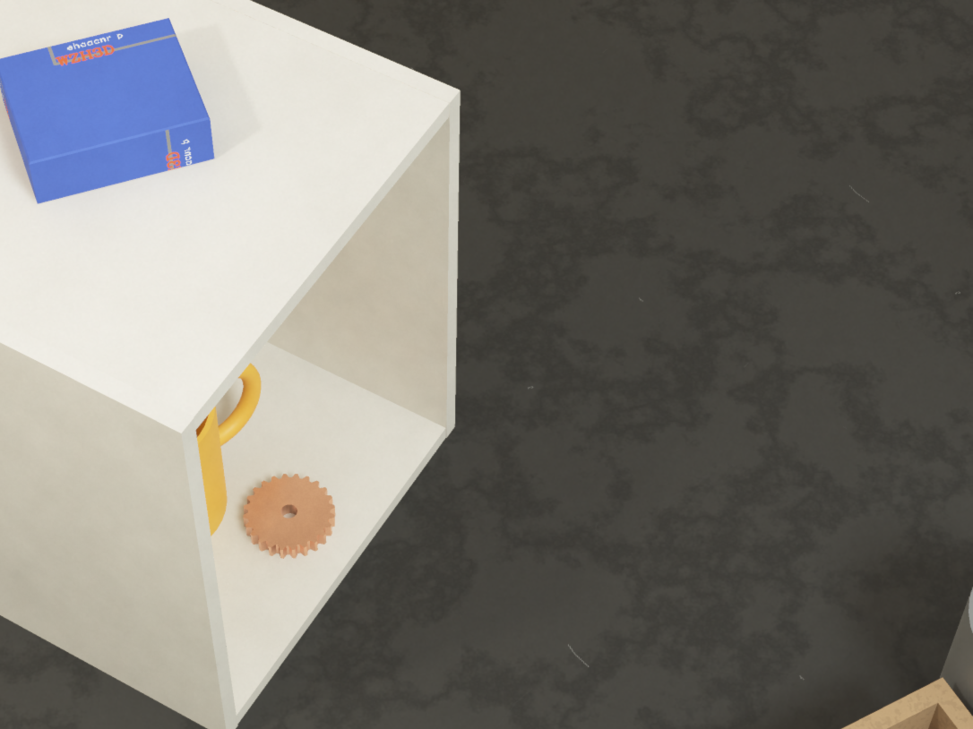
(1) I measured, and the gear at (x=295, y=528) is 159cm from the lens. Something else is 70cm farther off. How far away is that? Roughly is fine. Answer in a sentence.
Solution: That would be 229cm.
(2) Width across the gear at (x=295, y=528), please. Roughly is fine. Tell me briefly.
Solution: 6cm
